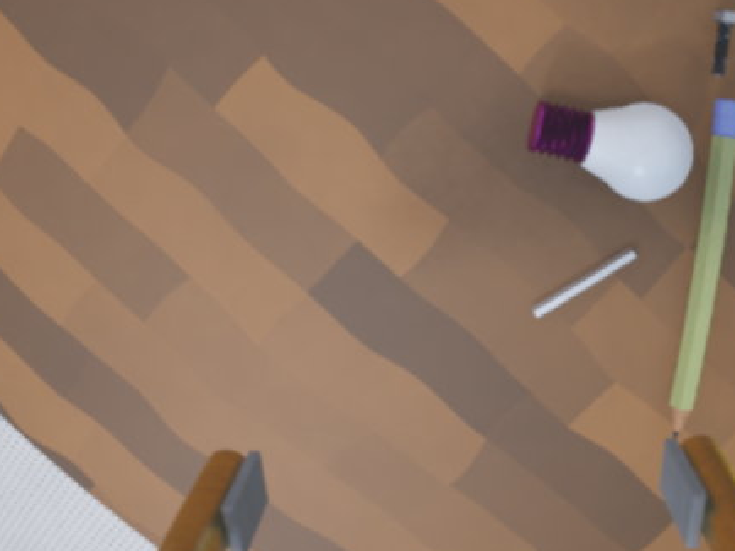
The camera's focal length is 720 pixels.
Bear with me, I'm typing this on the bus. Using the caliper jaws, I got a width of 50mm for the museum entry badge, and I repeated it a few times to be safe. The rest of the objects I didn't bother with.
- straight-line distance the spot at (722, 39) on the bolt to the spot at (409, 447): 178mm
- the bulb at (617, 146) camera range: 198mm
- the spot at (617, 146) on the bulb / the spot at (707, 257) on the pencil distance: 56mm
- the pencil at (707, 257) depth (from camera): 220mm
